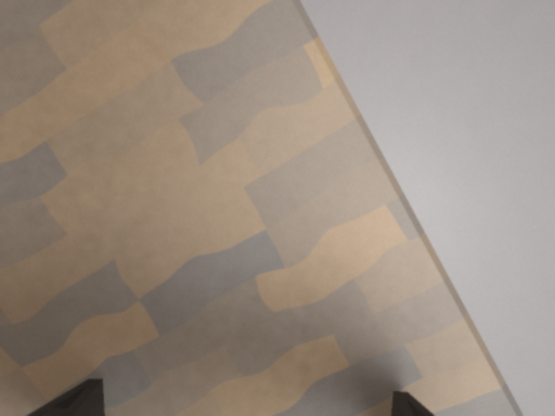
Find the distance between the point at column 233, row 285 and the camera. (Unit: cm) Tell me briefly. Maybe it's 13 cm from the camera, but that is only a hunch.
Around 12 cm.
